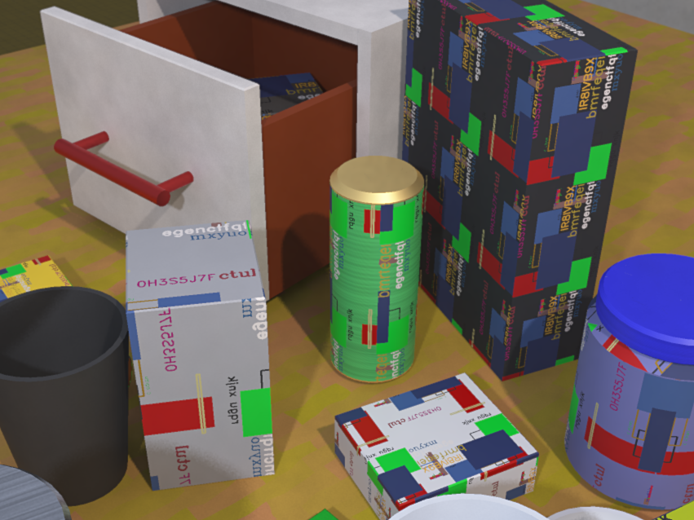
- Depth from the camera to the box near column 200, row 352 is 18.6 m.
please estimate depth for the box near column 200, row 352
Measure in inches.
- Roughly 18.6in. The 18.6 m figure must have the wrong number or unit.
